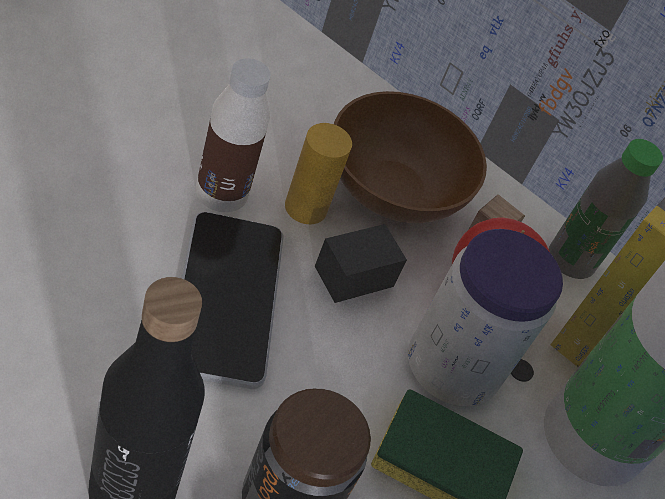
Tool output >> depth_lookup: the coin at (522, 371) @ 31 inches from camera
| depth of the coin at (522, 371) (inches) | 31 |
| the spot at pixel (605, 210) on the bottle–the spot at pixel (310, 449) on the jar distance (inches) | 13.2 |
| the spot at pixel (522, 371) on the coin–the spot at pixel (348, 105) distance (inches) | 10.1 |
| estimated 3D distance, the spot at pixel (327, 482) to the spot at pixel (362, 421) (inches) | 1.7 |
